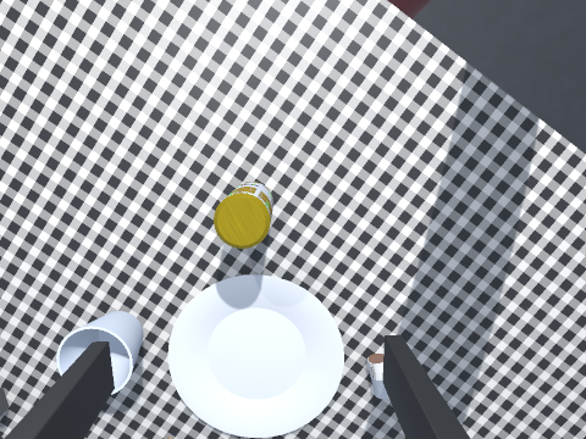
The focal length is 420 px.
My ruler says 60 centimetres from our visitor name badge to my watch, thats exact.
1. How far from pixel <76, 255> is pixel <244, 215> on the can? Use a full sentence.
The straight-line distance between pixel <244, 215> on the can and pixel <76, 255> is 27.5 centimetres.
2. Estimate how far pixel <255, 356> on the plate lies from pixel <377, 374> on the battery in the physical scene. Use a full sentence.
The distance from pixel <377, 374> on the battery to pixel <255, 356> on the plate is 15.8 centimetres.
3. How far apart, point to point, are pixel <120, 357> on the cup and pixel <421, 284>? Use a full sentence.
Between pixel <120, 357> on the cup and pixel <421, 284>, the distance is 40.1 centimetres.
